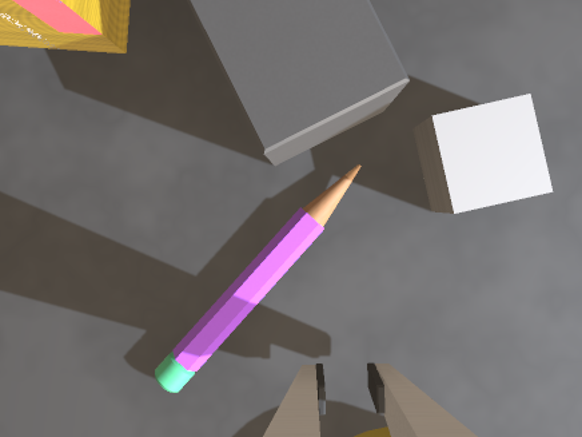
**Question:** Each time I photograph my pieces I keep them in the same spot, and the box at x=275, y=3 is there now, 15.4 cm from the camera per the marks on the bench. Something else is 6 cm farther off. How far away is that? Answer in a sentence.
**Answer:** Going by the figure you gave, it's 21.4 cm.

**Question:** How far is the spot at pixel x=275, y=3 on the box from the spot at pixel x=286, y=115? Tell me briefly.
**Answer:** Straight line: 3.2 cm.

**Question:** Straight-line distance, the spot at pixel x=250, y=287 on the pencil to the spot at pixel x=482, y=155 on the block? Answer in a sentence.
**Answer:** It comes to 9.3 cm.

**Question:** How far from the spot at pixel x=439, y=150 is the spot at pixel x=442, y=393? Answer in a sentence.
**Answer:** It comes to 9.6 cm.

